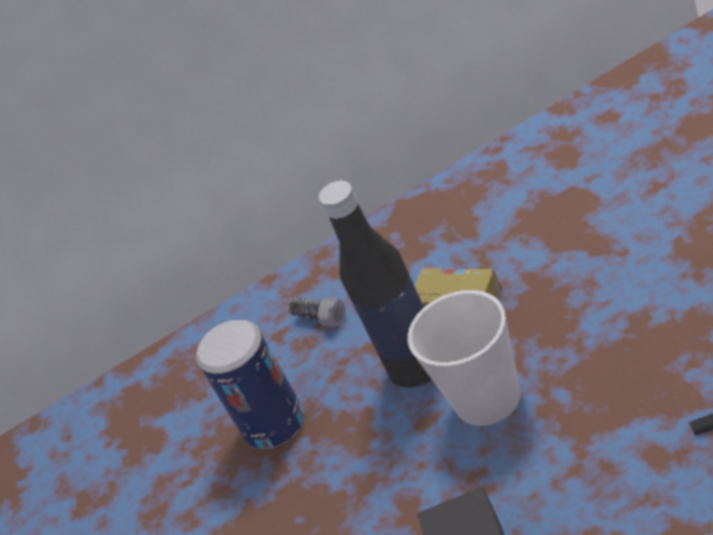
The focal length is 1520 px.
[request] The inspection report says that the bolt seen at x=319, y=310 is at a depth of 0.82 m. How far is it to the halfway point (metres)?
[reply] 0.41
